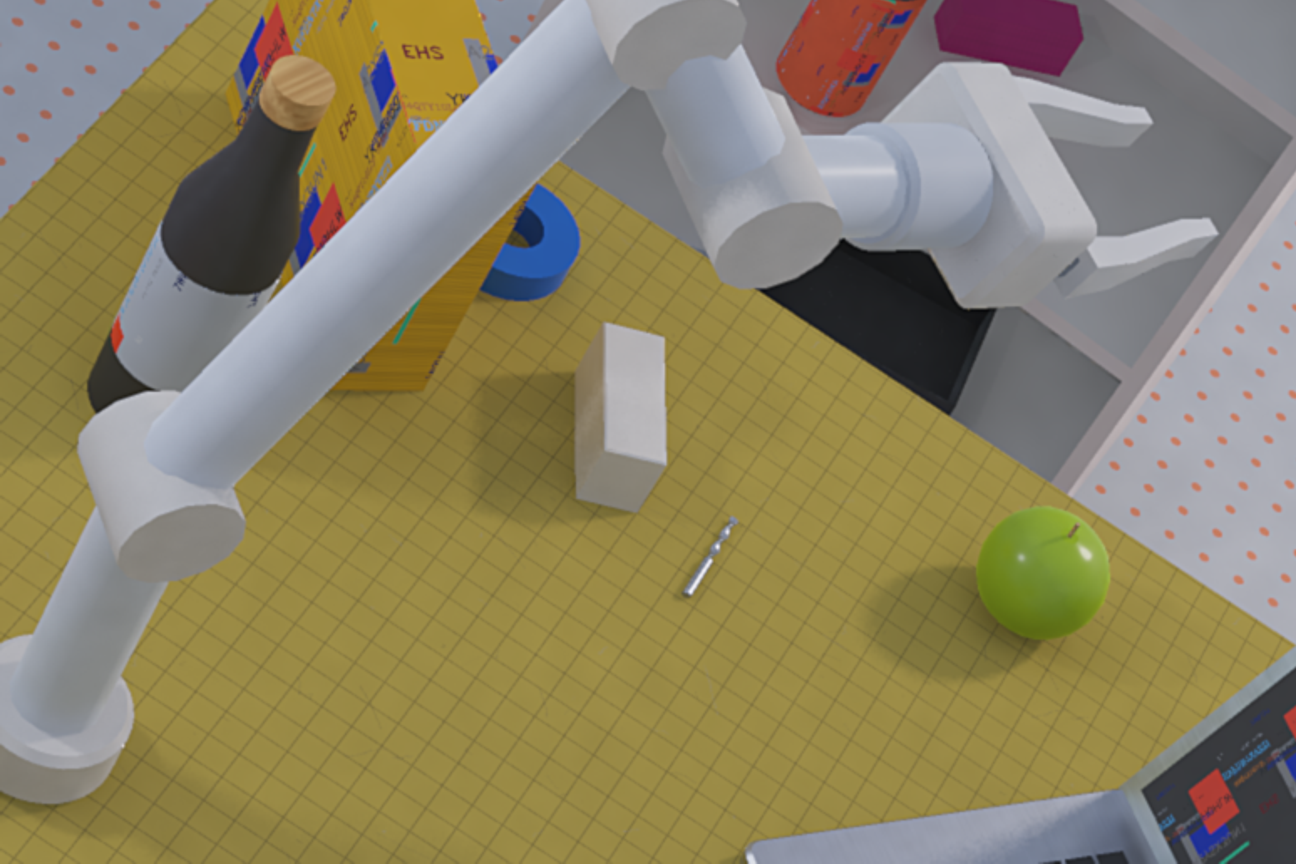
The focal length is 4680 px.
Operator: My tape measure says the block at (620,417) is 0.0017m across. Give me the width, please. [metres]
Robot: That 0.0017m doesn't fit this picture. I'd estimate 0.05m.
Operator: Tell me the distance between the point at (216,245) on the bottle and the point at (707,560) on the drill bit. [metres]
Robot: 0.33m
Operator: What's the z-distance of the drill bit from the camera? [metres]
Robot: 2.33m
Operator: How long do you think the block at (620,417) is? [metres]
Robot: 0.09m
